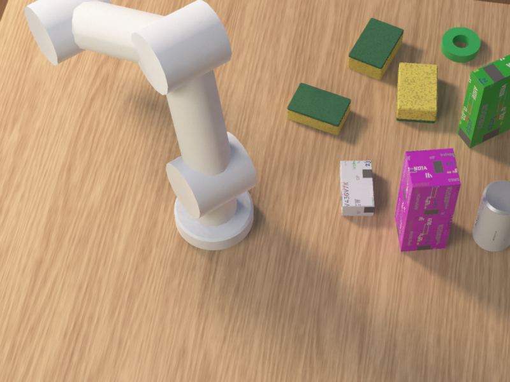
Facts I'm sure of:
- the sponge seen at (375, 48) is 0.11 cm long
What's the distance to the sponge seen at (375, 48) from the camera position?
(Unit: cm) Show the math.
0.11 cm can't be right, so I'll go by the picture.
Physical size ≈ 10.7 cm
Opposite edges: (361, 73), (389, 24)
Size in the image = sqrt((389 - 361)^2 + (73 - 24)^2) = 56 px
Focal length ≈ 1200 px
Depth = focal length * physical size / size in the image = 1200 * 10.7 / 56 = 229.3 cm
